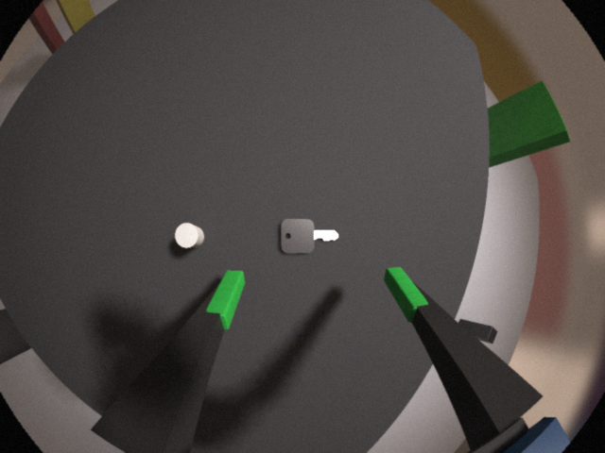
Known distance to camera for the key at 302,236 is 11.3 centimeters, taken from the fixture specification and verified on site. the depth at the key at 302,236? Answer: 11.3 centimeters.
